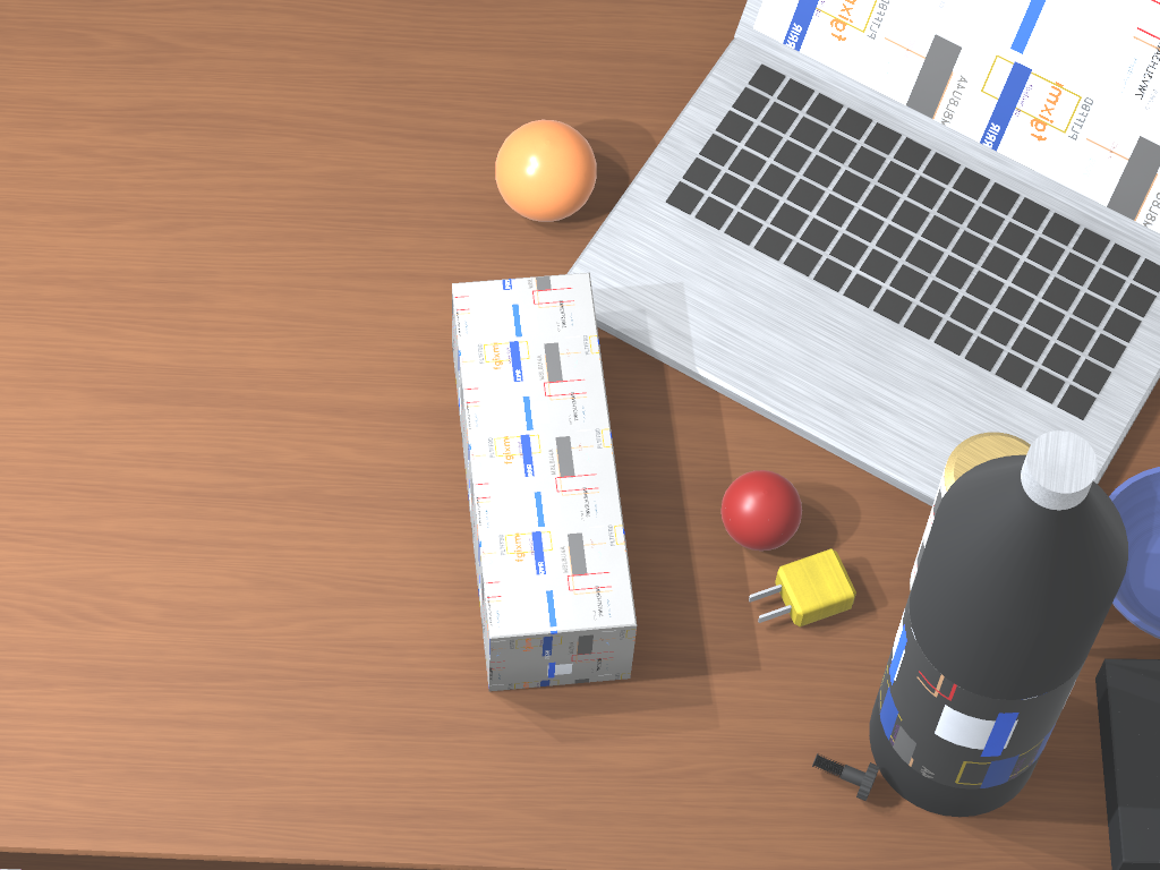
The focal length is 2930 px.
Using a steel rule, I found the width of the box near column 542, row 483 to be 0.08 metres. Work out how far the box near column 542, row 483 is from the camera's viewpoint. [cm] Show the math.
Real span = 8.0 cm (given)
Edge pixels: (468, 488), (616, 473)
Span in pixels = √((616 − 468)² + (488 − 473)²) = 149 px
Depth = focal length × real span / span in pixels = 2930 × 8.0 / 149 = 157.3 cm
